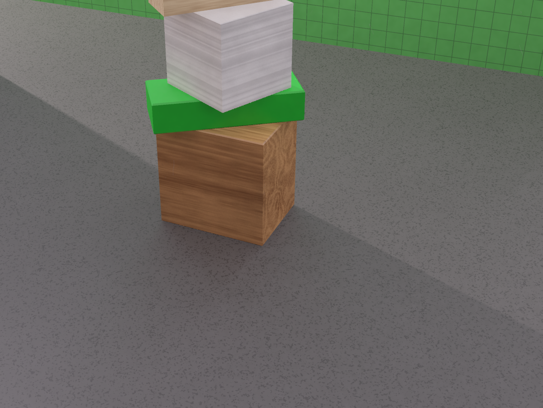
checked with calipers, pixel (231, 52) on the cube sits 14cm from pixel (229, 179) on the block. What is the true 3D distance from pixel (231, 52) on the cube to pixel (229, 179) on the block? 14cm.
